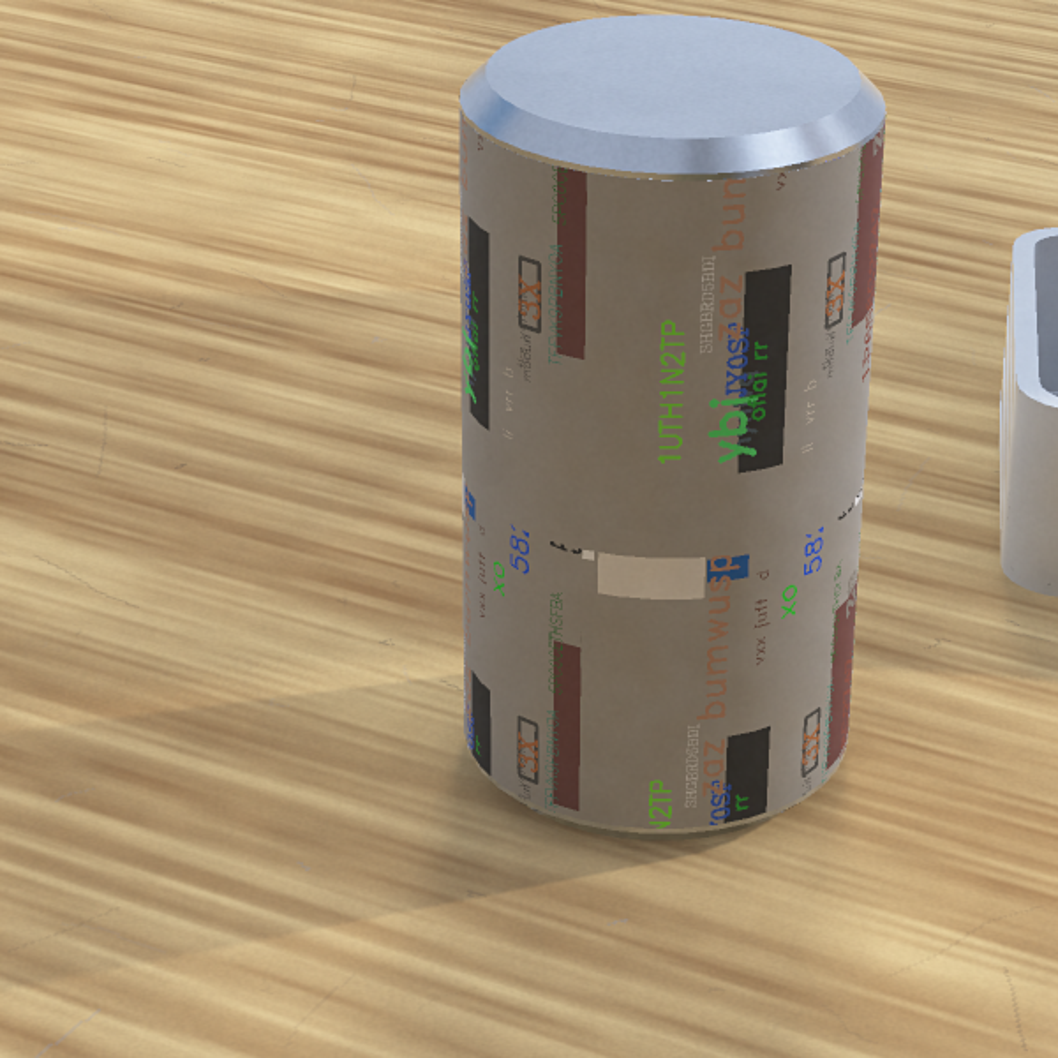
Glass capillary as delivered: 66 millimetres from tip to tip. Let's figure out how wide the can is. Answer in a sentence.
Measured across, the can comes to 64 millimetres.
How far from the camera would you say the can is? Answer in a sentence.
The camera is separated from the can by 456 millimetres.
